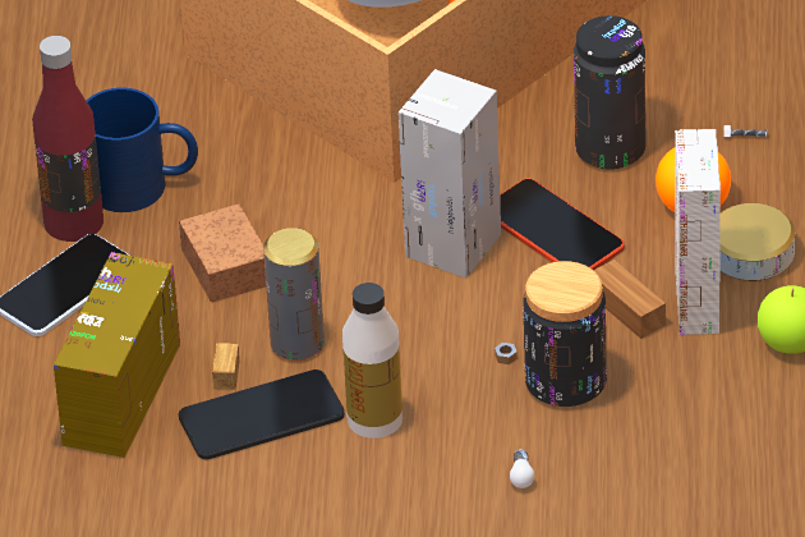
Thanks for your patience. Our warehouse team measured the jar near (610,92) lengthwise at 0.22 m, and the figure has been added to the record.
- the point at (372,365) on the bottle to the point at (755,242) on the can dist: 0.61 m
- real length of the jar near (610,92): 0.22 m
